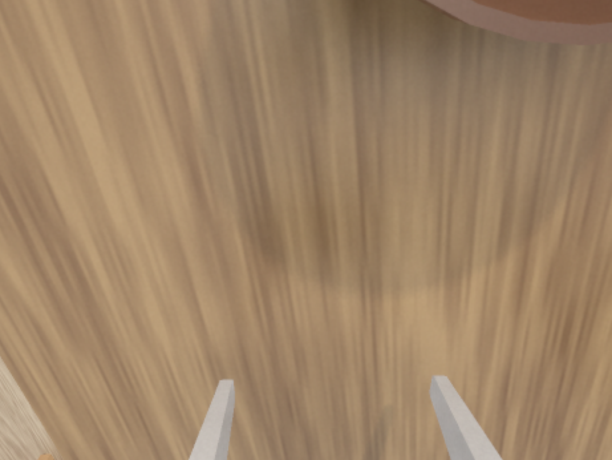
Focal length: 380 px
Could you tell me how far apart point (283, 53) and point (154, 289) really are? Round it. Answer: 9 centimeters
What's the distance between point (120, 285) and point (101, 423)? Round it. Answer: 8 centimeters
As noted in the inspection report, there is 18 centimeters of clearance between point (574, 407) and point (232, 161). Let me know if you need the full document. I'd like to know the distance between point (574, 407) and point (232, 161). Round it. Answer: 18 centimeters
